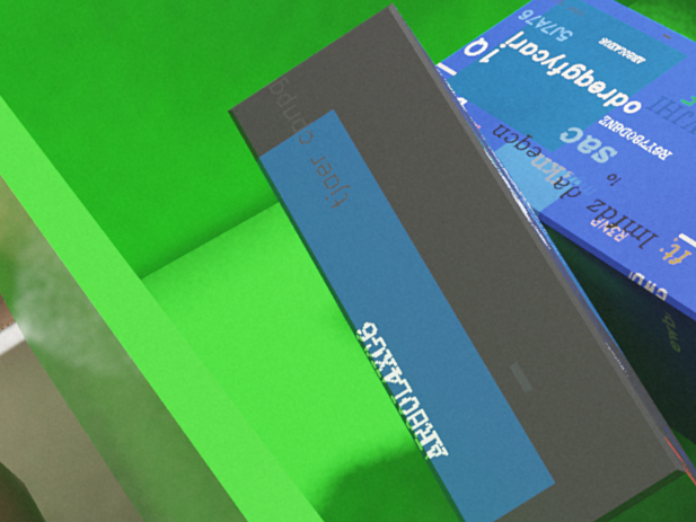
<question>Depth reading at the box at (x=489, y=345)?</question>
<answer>about 26.1 cm</answer>
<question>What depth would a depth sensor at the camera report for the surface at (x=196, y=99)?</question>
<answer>about 39.7 cm</answer>
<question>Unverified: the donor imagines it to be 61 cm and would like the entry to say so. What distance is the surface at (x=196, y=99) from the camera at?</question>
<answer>about 39.7 cm</answer>
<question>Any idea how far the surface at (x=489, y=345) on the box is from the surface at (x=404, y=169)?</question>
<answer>about 2.8 cm</answer>
